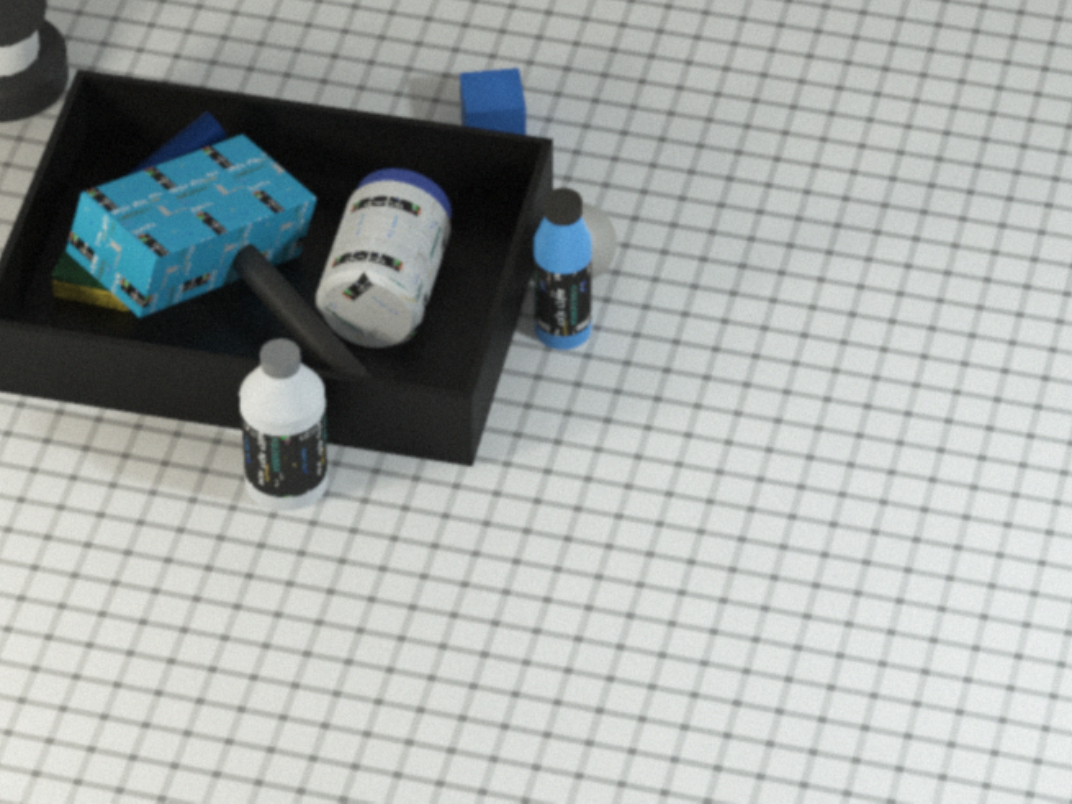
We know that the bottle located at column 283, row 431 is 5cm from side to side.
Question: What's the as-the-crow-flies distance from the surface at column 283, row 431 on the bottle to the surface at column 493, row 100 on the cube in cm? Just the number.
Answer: 35

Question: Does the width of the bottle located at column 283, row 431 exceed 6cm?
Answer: no

